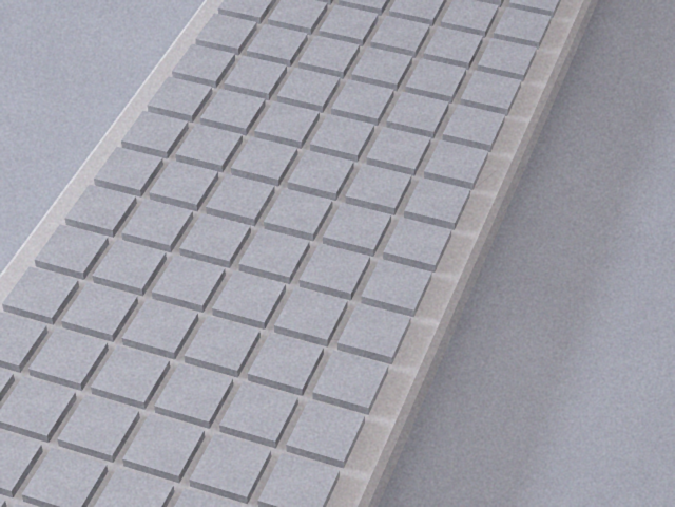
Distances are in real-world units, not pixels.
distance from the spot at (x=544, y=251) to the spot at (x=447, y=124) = 5.4 cm.
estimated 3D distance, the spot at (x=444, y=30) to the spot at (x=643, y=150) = 8 cm.
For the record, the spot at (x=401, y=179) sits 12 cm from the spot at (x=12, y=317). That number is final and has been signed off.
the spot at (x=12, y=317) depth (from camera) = 41.4 cm.
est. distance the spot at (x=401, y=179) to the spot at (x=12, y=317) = 12 cm.
